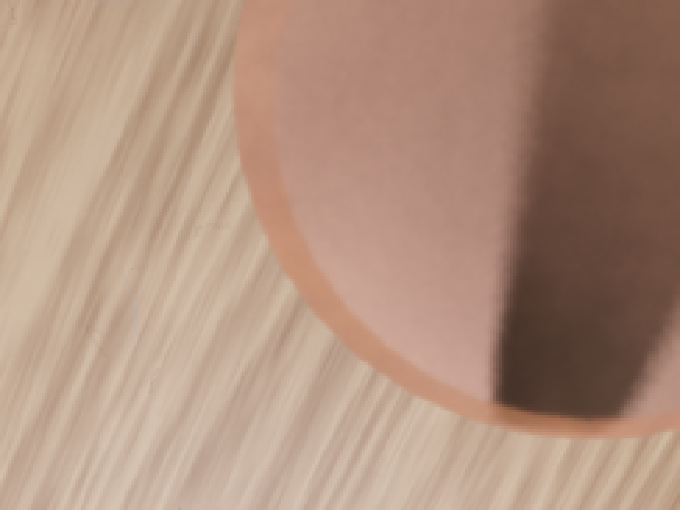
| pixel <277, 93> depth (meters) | 0.122 |
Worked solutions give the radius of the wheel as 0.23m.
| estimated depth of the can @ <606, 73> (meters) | 0.12 |
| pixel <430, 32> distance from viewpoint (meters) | 0.12 |
